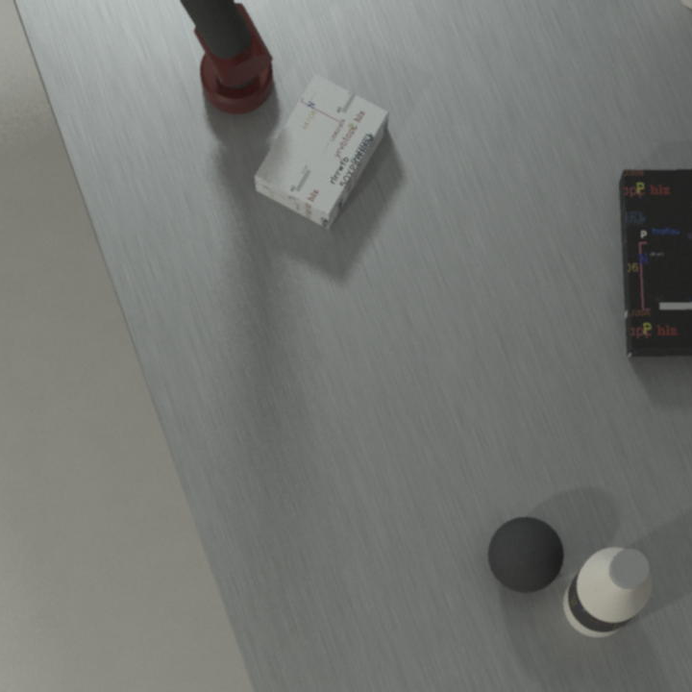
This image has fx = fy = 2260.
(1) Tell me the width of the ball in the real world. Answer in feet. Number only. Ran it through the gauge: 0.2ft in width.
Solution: 0.2
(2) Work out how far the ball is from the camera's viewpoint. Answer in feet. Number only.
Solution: 6
